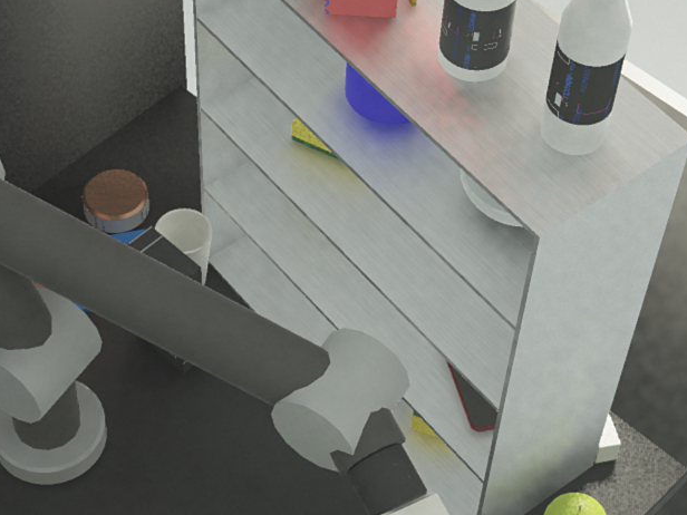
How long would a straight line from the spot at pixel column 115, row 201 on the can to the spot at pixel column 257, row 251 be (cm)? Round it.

19 cm

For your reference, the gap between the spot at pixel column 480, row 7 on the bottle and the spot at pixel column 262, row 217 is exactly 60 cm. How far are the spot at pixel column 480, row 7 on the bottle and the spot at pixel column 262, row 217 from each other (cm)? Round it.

60 cm

